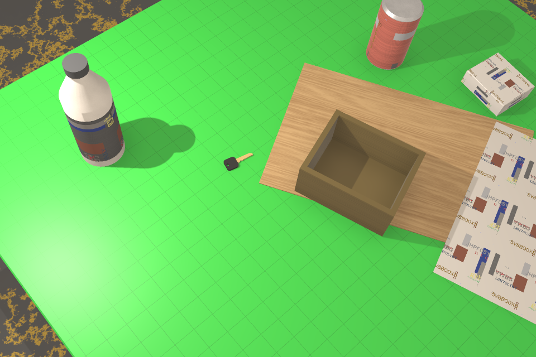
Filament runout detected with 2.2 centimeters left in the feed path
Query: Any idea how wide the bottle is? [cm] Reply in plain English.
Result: The physical width of the bottle comes out to 6.3 centimeters.
